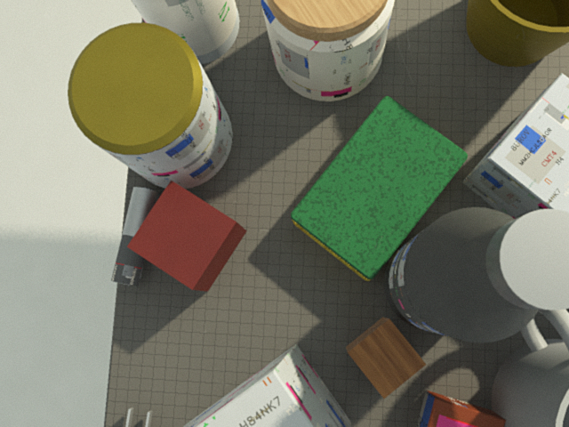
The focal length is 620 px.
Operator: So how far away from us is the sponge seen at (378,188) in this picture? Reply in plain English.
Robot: The distance from the camera to the sponge seen at (378,188) is 39.1cm.
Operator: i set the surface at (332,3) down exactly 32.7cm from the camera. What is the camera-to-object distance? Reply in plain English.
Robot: Measured from the camera, the surface at (332,3) is 32.7cm away.
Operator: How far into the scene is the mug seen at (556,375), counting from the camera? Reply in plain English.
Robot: The distance from the camera to the mug seen at (556,375) is 31cm.
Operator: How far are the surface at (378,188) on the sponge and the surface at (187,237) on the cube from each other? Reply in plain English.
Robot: The surface at (378,188) on the sponge and the surface at (187,237) on the cube are 12.3cm apart.
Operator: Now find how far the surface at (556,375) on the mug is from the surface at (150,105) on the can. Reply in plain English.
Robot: From the surface at (150,105) on the can to the surface at (556,375) on the mug it is 24.9cm.
